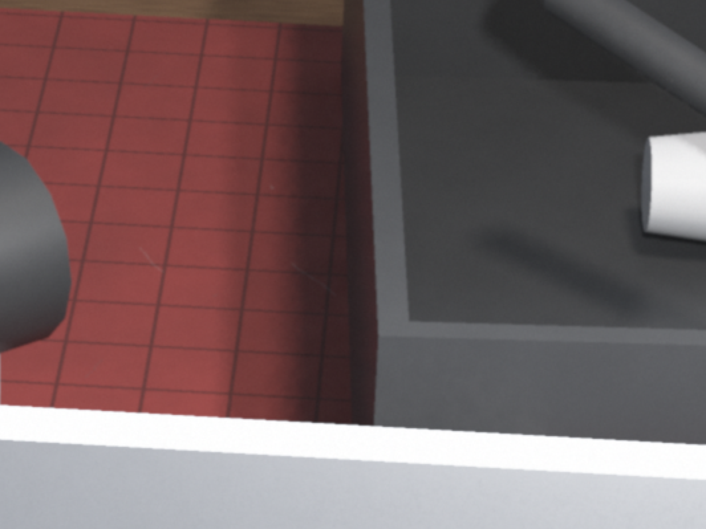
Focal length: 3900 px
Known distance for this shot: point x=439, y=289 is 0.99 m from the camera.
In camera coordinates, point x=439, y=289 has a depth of 0.99 m.
